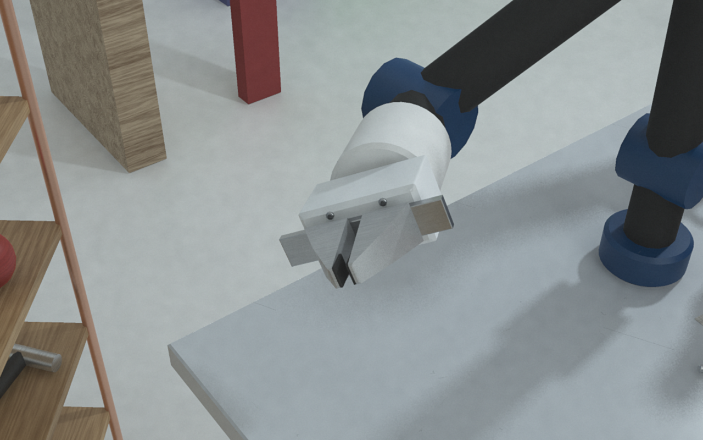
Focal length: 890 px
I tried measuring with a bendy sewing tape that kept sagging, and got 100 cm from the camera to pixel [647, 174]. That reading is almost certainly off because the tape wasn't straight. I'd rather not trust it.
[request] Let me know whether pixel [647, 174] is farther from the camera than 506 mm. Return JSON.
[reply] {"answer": true}
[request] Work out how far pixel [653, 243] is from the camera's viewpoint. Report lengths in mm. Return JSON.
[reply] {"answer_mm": 796}
